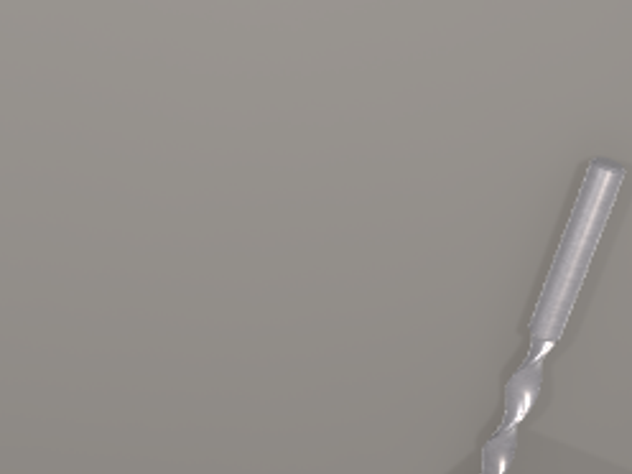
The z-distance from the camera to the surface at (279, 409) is 21.7 cm.
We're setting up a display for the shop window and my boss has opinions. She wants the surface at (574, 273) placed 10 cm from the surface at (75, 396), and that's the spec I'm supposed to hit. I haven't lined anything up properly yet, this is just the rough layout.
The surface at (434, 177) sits 19.4 cm from the camera.
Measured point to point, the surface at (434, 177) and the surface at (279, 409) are 5.9 cm apart.
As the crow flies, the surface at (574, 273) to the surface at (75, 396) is 10.1 cm.
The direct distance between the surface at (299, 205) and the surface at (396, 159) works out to 2 cm.
